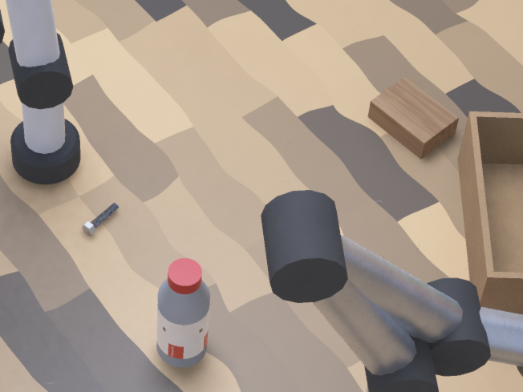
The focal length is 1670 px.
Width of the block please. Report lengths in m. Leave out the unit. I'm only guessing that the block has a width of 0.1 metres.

0.08

